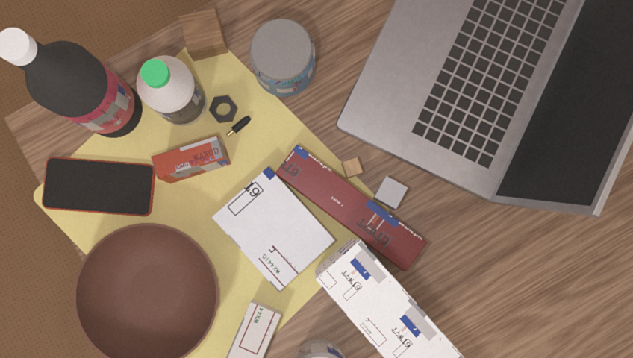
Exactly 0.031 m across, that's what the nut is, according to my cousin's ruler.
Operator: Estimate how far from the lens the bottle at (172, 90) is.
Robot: 0.755 m
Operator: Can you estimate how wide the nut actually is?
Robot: 0.031 m
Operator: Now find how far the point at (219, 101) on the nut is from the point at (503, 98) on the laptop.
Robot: 0.372 m
